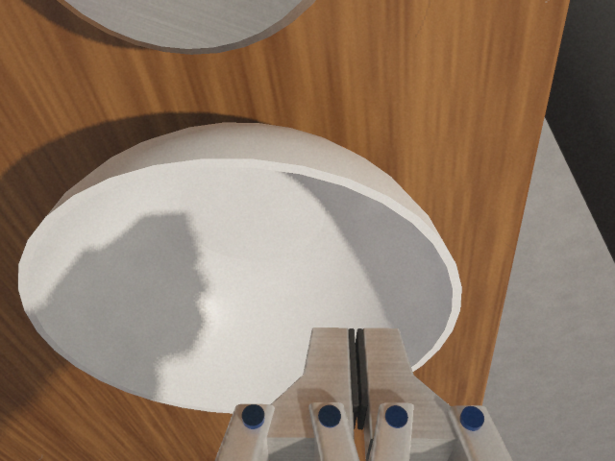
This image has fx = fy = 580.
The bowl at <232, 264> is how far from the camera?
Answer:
About 265 millimetres.
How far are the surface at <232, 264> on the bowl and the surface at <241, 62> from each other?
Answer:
About 102 millimetres.
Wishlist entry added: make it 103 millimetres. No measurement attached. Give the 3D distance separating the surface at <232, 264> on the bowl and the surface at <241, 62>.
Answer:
About 102 millimetres.
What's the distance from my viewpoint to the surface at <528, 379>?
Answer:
About 2039 millimetres.
